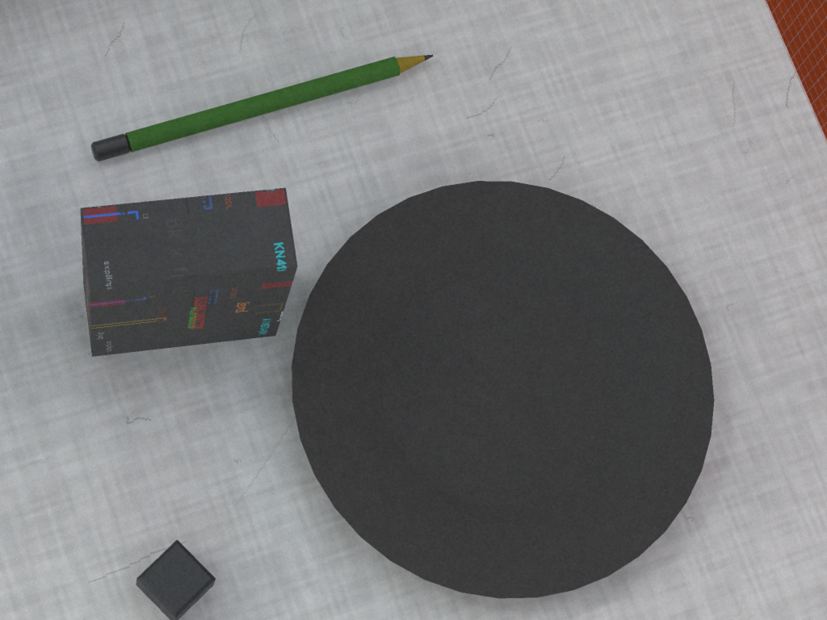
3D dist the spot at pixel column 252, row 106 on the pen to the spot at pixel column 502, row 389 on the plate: 154 mm
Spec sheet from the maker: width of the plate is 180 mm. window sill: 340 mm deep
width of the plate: 180 mm
